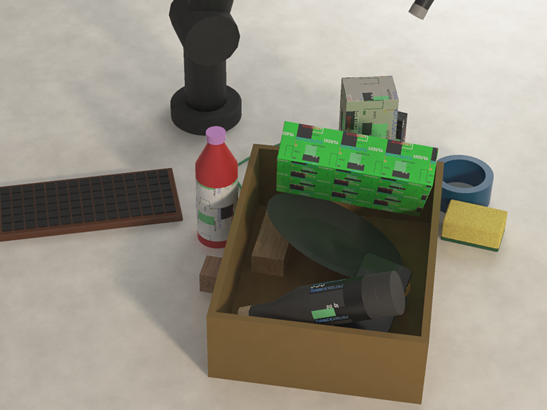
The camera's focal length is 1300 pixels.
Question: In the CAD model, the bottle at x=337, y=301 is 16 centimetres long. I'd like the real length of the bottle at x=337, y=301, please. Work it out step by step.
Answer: True span ≈ 16.0 cm (as stated)
Answer: 16.0 cm
